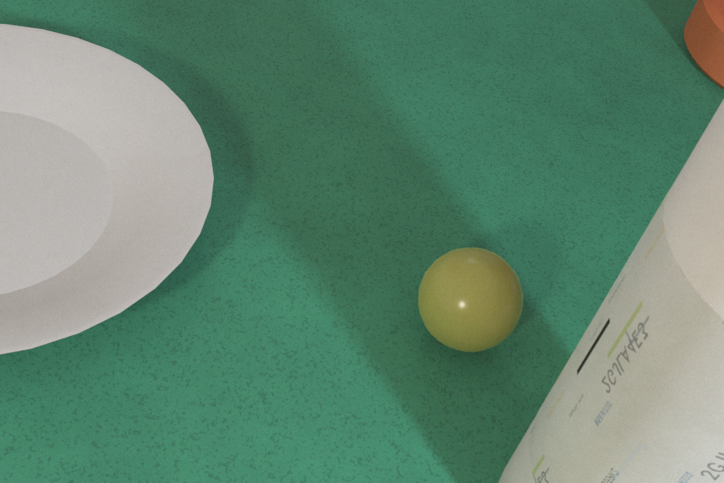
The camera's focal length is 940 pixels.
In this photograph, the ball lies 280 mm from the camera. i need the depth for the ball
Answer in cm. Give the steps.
Depth ≈ 28.0 cm (given)
There's nothing to calculate: the depth is 28.0 cm.
